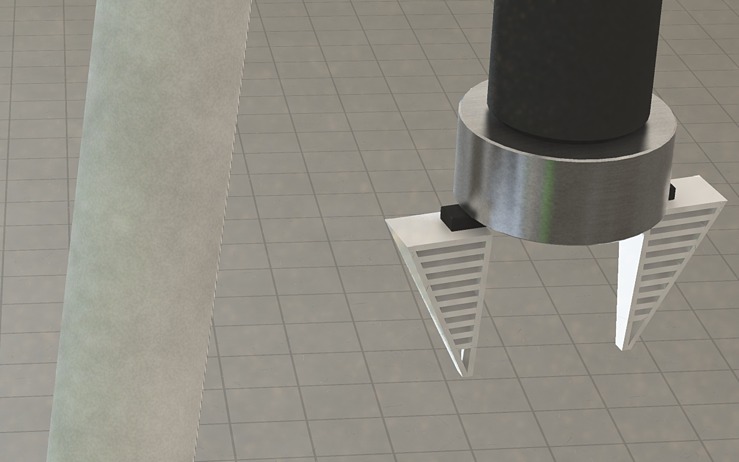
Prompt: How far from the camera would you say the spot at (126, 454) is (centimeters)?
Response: 65.7

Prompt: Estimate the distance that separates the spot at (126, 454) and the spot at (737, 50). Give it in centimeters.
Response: 143.4

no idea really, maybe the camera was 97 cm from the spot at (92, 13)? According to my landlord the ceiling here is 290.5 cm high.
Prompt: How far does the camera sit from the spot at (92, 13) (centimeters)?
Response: 207

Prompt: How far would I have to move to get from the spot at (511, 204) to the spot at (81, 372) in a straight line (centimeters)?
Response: 22.8

